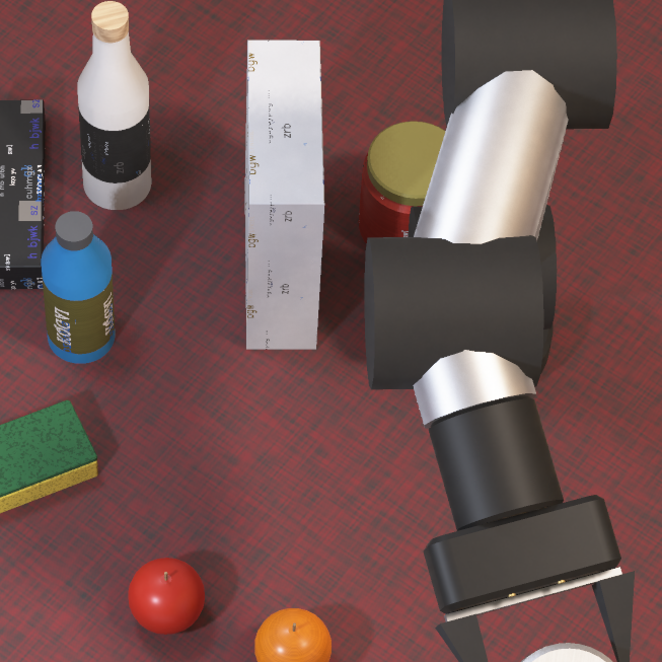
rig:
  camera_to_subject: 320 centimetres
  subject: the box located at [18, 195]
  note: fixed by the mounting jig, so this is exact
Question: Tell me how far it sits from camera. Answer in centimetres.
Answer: 320 centimetres.

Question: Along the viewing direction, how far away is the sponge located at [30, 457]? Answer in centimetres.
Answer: 302 centimetres.

